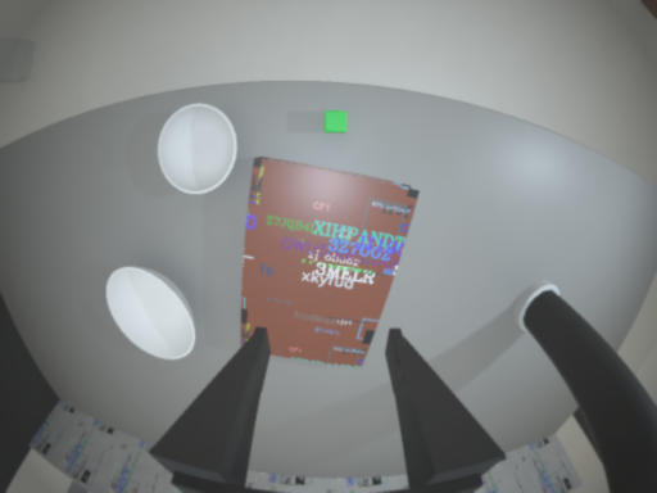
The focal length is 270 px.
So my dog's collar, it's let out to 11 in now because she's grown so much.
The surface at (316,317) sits 13 in from the camera.
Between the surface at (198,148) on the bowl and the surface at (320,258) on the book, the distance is 7 in.
